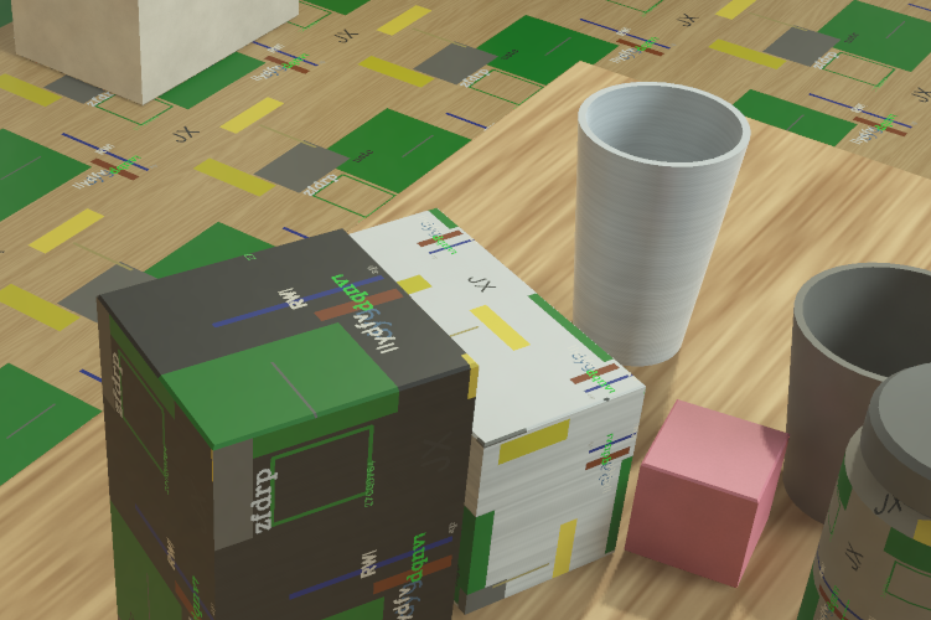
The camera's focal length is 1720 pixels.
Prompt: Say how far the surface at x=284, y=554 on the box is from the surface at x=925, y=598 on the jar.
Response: 176 mm

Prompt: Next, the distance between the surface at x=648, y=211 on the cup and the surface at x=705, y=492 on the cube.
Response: 124 mm

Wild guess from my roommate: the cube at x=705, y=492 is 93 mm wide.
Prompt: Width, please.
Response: 48 mm

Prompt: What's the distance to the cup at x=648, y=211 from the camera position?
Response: 661 mm

